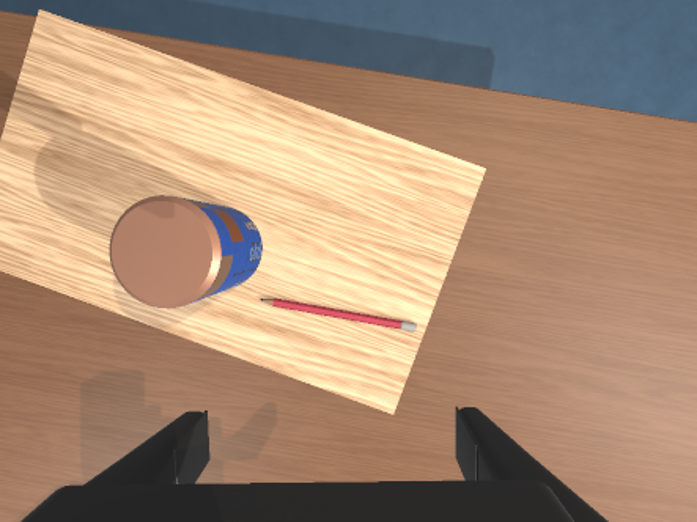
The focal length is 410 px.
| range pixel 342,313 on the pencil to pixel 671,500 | 14in. |
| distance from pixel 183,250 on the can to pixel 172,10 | 50in. |
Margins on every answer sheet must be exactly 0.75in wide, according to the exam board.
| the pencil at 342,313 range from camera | 14in. |
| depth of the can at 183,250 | 10in. |
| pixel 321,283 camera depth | 15in. |
